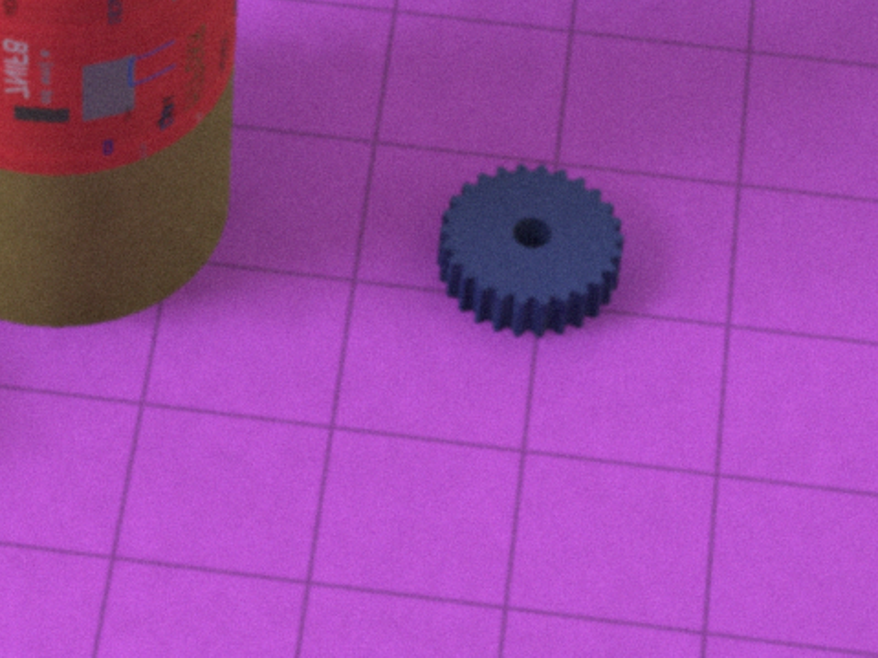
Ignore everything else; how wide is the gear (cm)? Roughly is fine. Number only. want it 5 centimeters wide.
3
